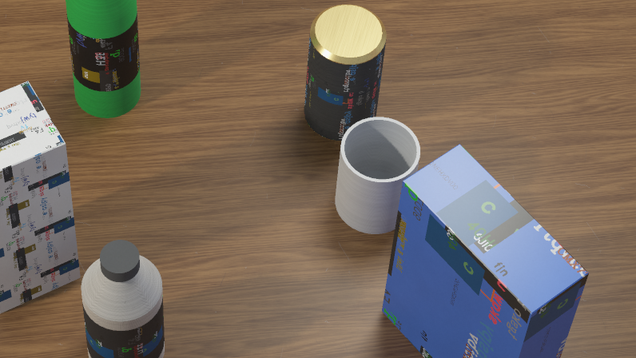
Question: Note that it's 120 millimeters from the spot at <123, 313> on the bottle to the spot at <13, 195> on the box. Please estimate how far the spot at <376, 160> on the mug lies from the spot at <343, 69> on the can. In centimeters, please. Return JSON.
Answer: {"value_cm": 10}

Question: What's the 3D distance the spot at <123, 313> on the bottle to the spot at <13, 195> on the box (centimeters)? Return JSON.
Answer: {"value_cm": 12}

